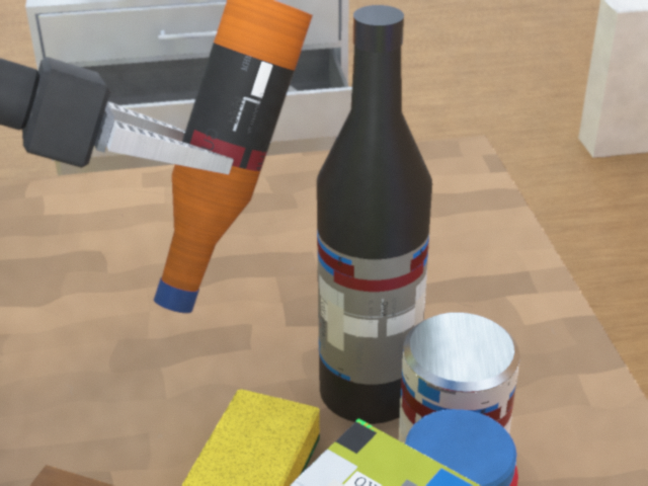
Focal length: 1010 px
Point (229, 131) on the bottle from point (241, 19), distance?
7.5 centimetres
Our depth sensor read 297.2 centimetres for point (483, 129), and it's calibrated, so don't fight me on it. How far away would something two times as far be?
594.4 centimetres
